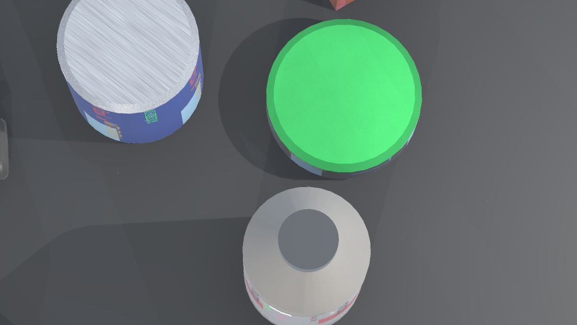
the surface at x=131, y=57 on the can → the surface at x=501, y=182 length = 0.23 m
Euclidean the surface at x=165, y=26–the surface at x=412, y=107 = 0.15 m
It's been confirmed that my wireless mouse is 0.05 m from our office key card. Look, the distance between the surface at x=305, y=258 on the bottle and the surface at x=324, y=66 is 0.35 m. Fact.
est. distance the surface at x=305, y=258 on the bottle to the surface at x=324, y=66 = 0.35 m
